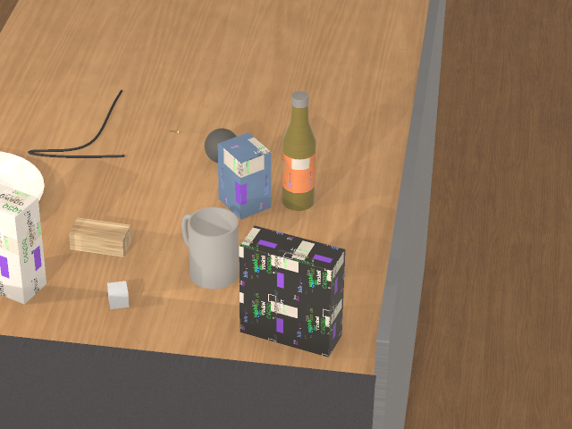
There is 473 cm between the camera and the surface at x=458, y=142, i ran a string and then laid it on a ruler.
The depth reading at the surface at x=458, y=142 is 473 cm.
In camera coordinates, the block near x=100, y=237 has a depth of 286 cm.
